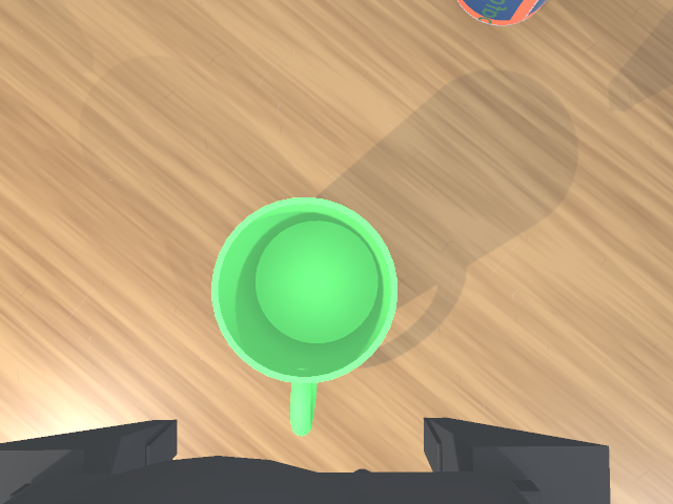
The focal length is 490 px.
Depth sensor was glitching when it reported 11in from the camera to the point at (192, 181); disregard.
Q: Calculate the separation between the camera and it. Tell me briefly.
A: The point at (192, 181) is at a depth of 12.8in.
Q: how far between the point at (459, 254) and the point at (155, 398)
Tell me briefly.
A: Measured in 3D, the distance from the point at (459, 254) to the point at (155, 398) is 8.6in.
